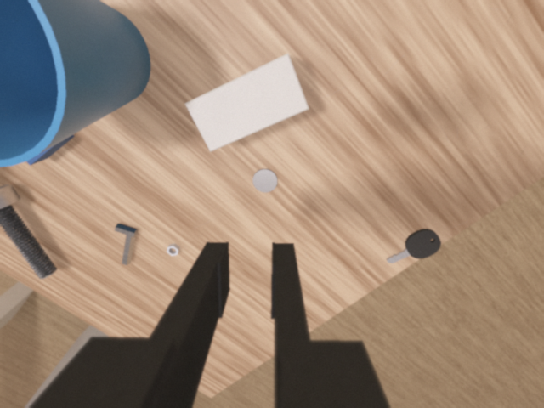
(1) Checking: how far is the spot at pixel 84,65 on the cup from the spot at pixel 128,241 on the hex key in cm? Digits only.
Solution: 17.5
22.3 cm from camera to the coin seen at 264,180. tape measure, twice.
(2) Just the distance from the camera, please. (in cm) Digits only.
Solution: 22.3
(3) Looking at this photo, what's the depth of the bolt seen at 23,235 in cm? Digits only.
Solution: 23.9
